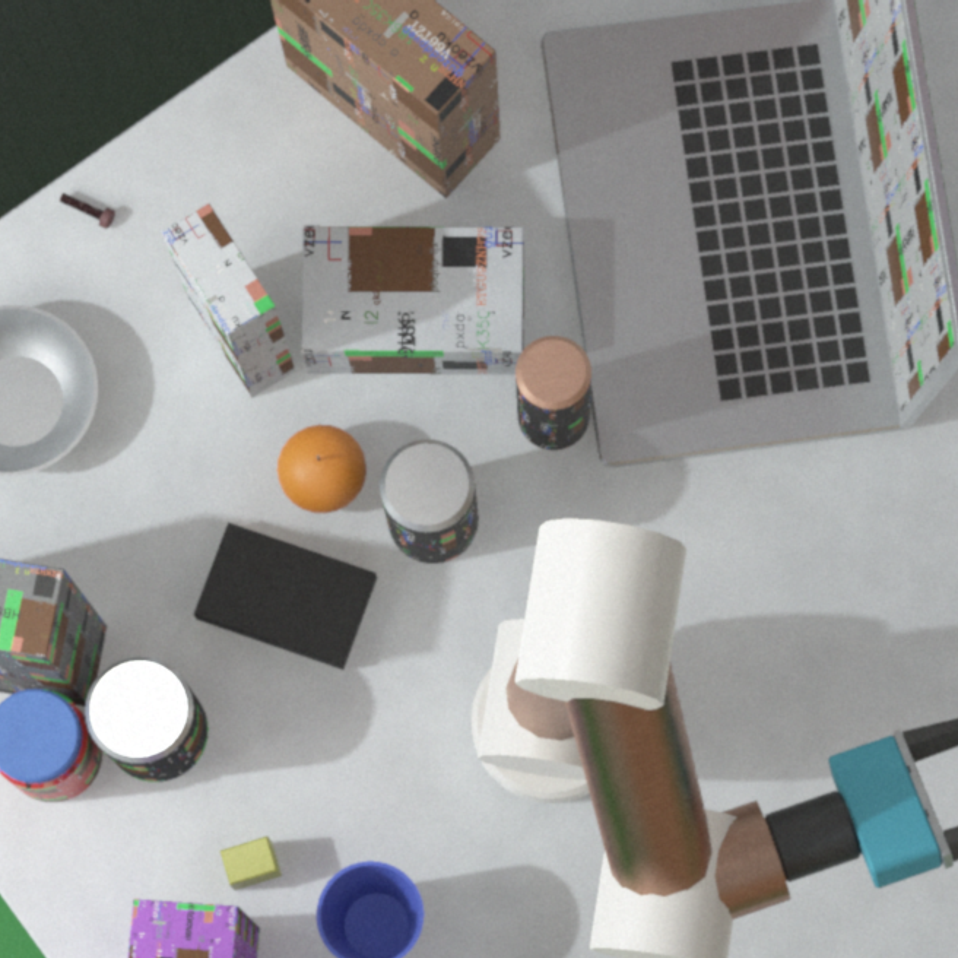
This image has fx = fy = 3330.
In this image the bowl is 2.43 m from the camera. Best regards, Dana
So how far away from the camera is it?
2.43 m

